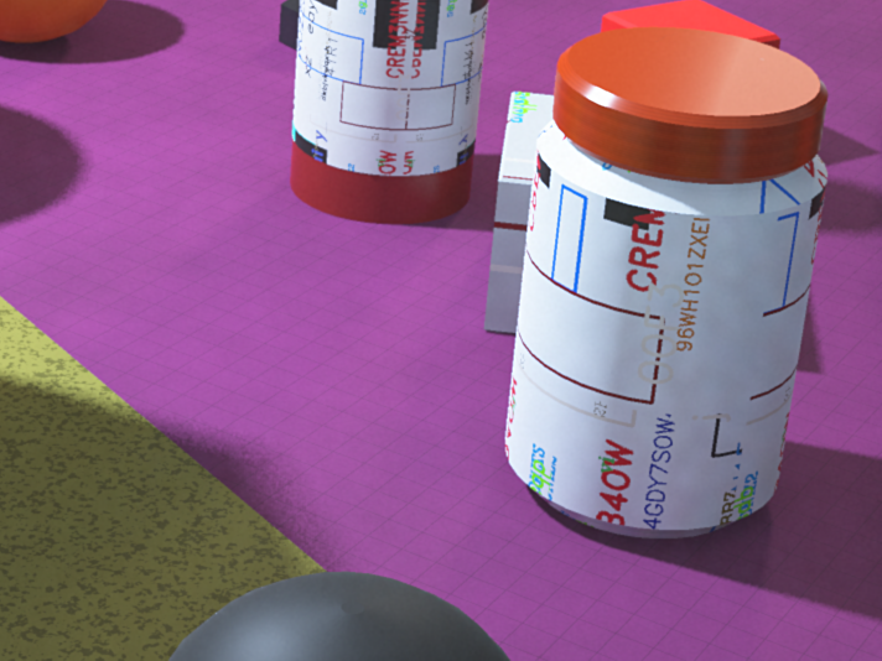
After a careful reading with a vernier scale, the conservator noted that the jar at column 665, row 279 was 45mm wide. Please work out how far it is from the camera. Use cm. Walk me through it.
Actual size = 4.5 cm (as stated)
Edge pixels: (524, 268), (806, 298)
Size in pixels = √((806 - 524)² + (298 - 268)²) = 284 px
Focal length ≈ 2270 px
Distance = focal length · actual size / size in pixels = 2270 · 4.5 / 284 = 36.0 cm
